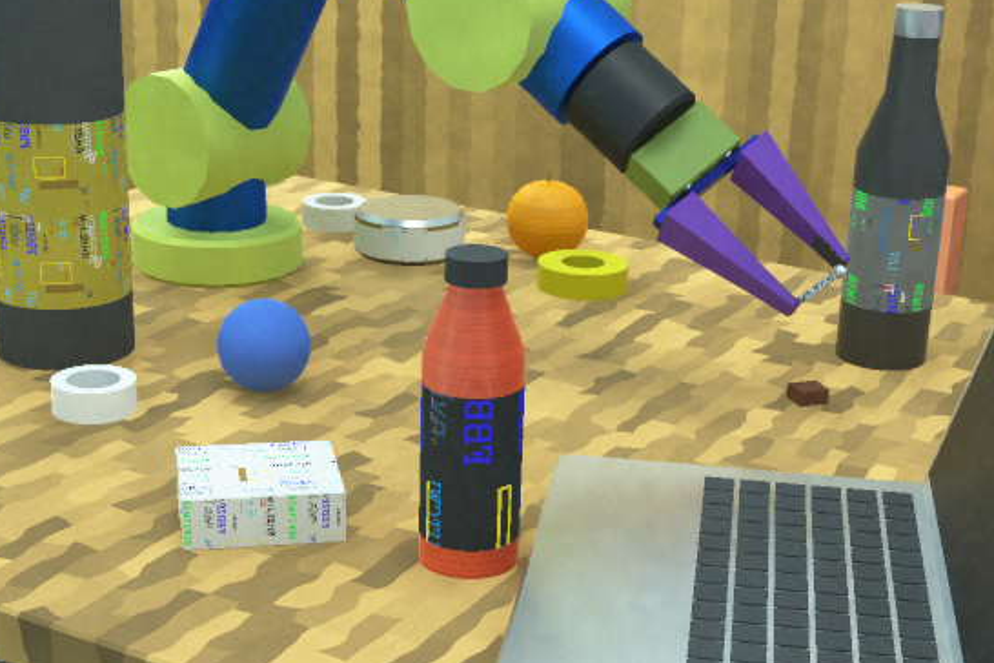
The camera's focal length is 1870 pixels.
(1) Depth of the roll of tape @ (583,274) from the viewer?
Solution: 1336 millimetres
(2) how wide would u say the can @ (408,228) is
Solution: 82 millimetres
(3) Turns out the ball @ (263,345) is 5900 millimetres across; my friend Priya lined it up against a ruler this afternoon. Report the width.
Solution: About 55 millimetres, going by the photo. Is 5900 millimetres a typo?
